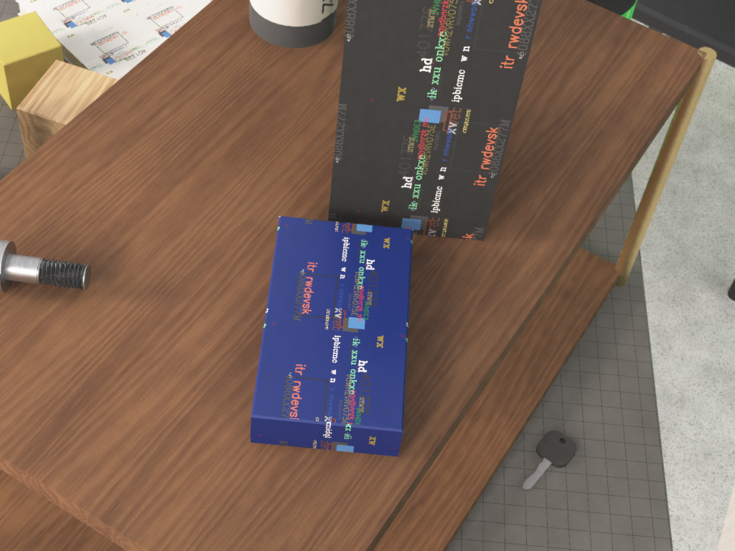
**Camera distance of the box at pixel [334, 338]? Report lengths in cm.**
Approximately 51.6 centimeters

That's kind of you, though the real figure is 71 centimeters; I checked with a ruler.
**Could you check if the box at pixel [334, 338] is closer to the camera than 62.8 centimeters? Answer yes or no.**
No

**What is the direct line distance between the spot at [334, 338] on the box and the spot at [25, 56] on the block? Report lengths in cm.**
Approximately 63.6 centimeters

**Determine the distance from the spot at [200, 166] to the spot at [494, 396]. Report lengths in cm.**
Approximately 36 centimeters

